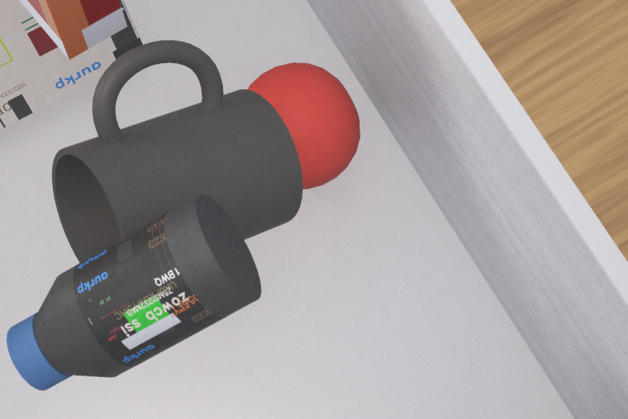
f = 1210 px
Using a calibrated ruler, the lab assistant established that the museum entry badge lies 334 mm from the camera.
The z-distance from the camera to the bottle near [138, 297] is 467 mm.
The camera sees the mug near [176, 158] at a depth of 523 mm.
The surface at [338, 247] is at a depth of 626 mm.
